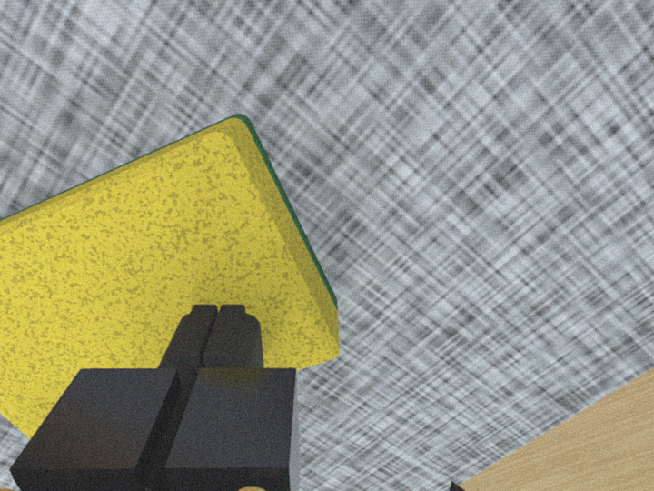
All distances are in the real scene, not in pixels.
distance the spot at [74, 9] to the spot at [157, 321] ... 8.2 cm
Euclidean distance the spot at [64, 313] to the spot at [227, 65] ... 8 cm
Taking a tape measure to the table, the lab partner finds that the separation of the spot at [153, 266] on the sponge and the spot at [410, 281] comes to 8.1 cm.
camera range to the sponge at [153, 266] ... 10.1 cm
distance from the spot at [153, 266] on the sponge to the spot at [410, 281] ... 8.1 cm
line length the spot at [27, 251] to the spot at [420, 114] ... 10.8 cm
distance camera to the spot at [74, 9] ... 9.9 cm
